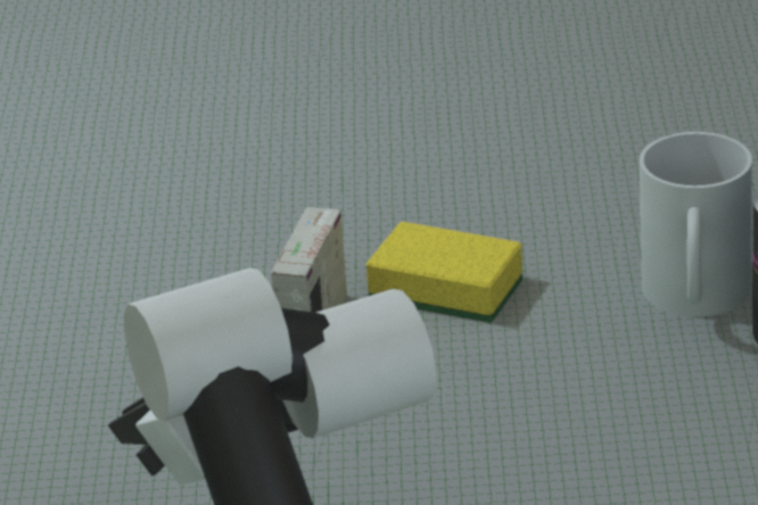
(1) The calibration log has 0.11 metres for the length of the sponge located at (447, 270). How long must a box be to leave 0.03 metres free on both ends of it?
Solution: That would be 0.17 metres.
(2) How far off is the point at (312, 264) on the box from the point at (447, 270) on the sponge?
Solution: Straight line: 0.11 metres.
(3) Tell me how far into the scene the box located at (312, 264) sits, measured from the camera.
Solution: 1.97 metres.
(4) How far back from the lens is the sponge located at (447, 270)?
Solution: That's 2.04 metres.
